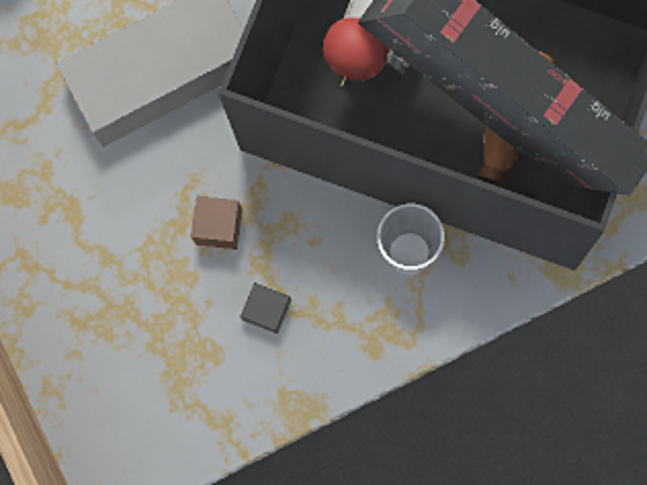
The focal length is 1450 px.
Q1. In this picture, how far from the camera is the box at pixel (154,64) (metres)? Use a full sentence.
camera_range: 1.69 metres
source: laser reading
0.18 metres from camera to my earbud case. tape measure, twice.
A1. The box at pixel (154,64) has a depth from the camera of 1.69 metres.

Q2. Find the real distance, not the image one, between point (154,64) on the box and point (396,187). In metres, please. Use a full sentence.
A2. Going straight from point (154,64) on the box to point (396,187) covers 0.32 metres.

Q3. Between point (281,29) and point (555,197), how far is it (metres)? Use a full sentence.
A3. Measured in 3D, the distance from point (555,197) to point (281,29) is 0.38 metres.

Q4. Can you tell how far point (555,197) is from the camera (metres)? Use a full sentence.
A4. The range from the camera to point (555,197) is 1.7 metres.

